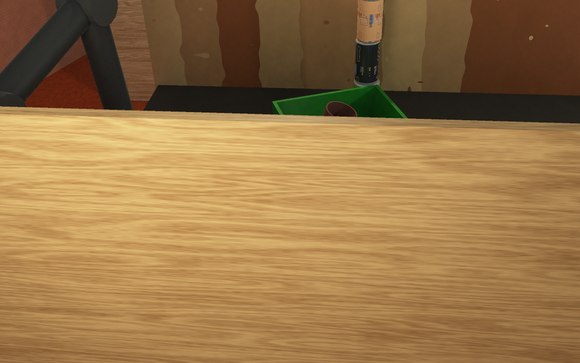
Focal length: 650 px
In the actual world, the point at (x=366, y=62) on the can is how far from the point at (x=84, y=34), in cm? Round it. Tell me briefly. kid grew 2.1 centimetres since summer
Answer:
About 79 centimetres.
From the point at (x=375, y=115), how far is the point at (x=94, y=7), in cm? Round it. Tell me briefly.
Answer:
Somewhere around 86 centimetres.
